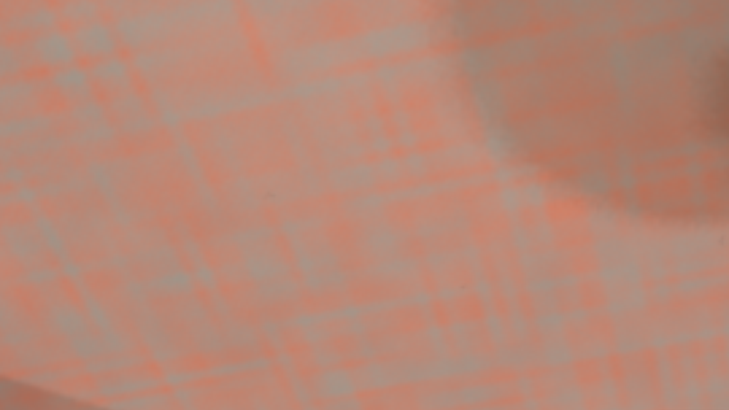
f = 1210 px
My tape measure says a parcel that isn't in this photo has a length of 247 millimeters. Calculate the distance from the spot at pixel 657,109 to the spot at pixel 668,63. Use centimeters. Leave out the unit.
1.2
